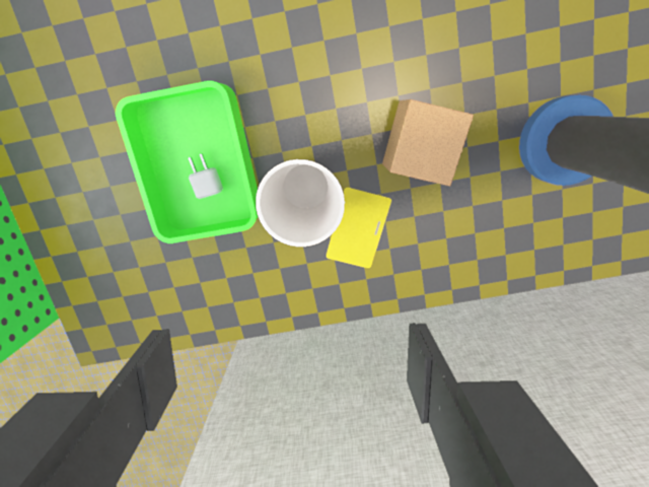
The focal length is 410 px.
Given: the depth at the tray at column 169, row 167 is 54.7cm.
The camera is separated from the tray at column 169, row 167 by 54.7cm.
